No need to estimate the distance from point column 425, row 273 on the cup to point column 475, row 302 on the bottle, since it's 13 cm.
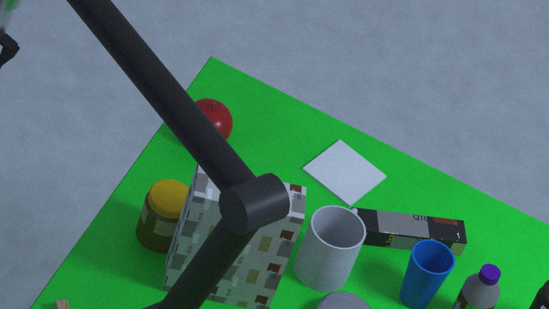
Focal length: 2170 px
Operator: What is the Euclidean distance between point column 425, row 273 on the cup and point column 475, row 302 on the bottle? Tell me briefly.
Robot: 13 cm, going by the figure you gave.
